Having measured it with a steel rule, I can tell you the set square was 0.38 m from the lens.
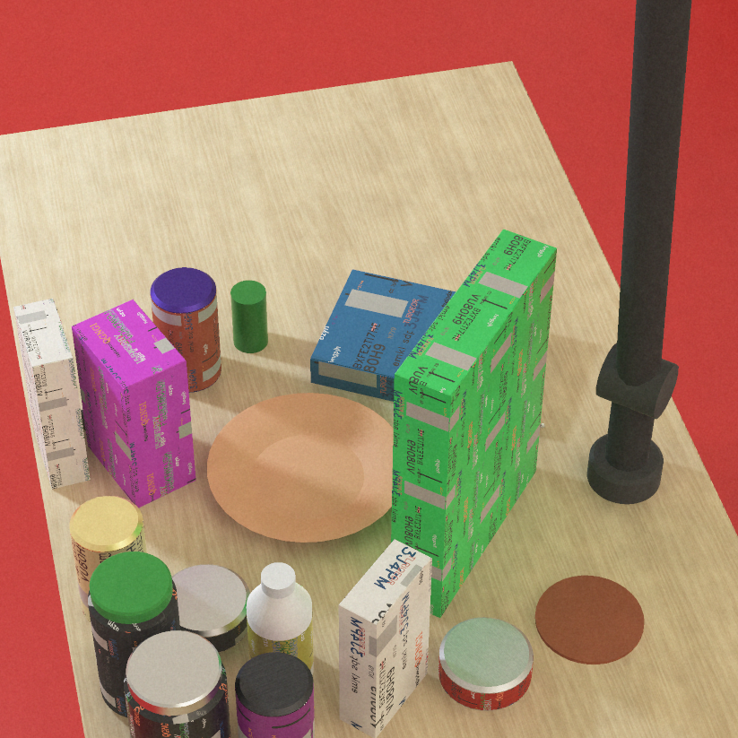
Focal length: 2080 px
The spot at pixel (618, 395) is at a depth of 1.95 m.
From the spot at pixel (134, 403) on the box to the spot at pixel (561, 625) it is 0.45 m.
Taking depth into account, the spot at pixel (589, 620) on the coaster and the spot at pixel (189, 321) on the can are 0.49 m apart.
